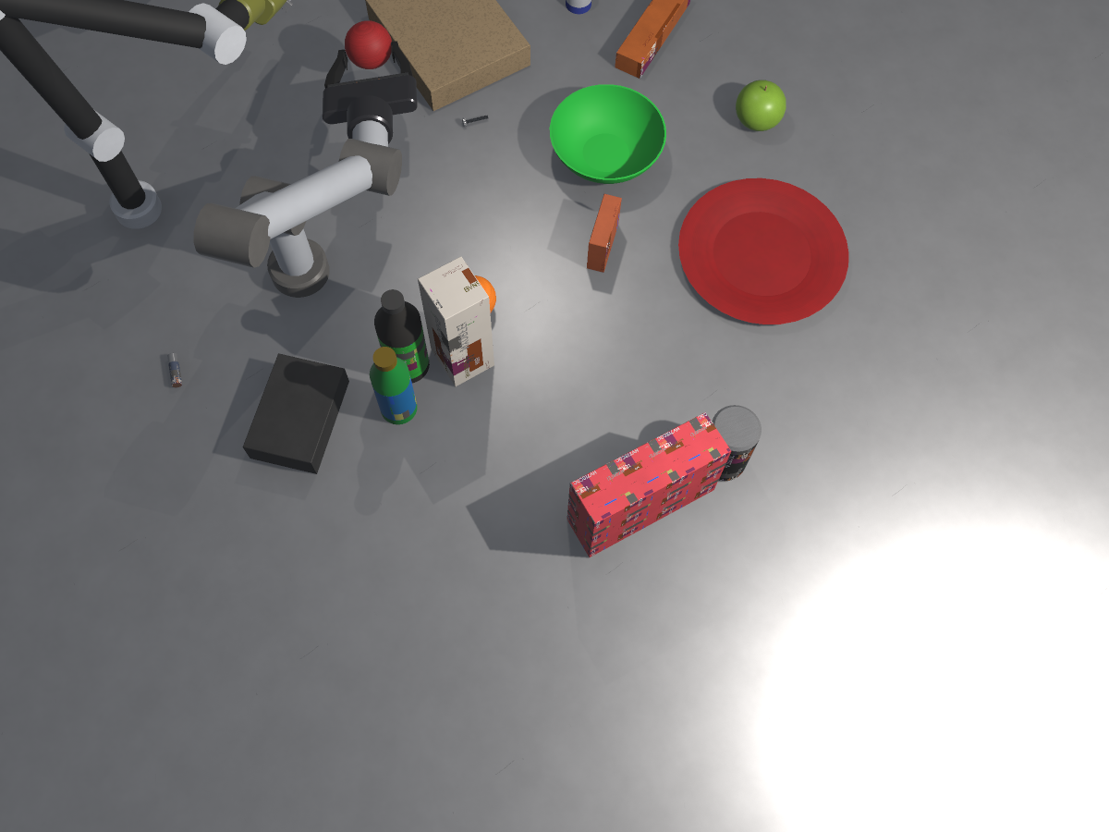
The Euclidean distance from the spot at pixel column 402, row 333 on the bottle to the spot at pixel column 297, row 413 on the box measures 0.2 metres.
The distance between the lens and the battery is 1.59 metres.
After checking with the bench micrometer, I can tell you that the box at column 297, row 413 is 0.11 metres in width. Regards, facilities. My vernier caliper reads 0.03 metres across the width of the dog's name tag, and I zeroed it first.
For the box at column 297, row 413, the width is 0.11 metres.
